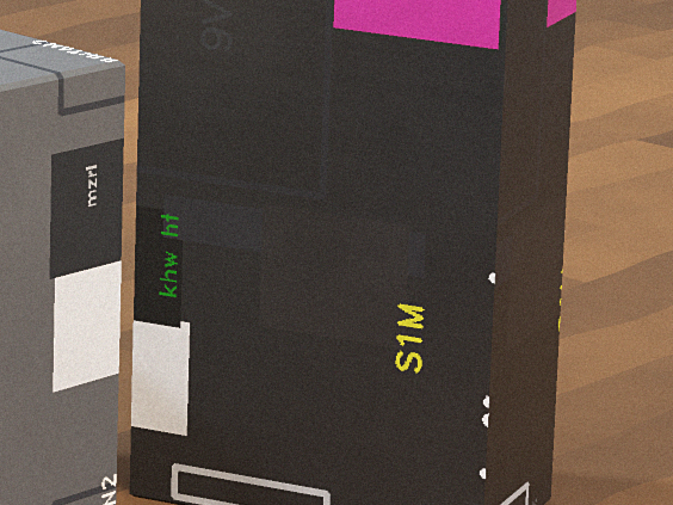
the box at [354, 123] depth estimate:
33 in
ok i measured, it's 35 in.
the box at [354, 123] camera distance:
35 in
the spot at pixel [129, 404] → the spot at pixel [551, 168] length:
6 in
